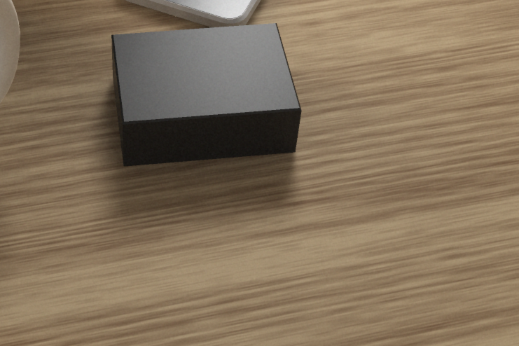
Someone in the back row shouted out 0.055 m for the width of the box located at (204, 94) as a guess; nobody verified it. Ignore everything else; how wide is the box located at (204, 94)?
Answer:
0.076 m
